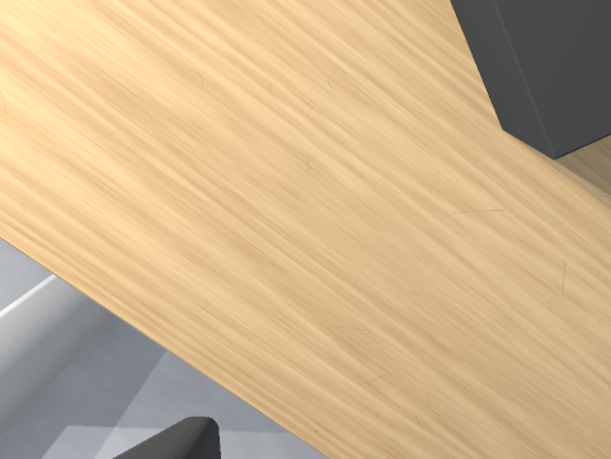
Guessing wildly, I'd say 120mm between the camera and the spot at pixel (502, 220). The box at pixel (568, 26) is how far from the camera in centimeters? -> It's about 22.3 cm away.
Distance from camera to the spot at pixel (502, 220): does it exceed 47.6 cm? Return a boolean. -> False
